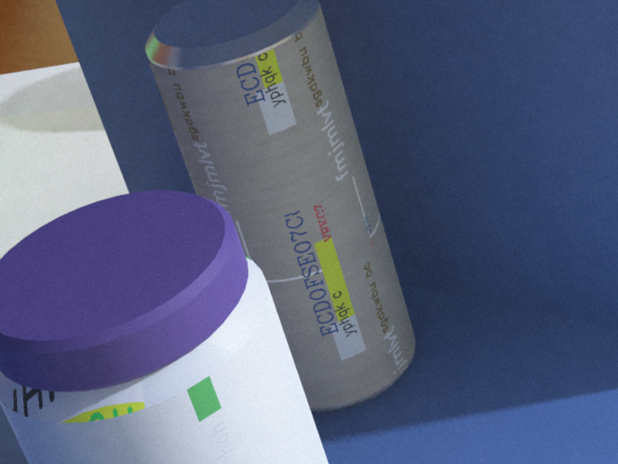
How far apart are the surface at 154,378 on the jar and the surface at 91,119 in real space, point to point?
Around 17 inches
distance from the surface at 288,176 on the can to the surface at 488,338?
Around 4.1 inches
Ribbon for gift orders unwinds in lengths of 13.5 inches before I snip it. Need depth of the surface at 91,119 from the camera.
Around 29.6 inches
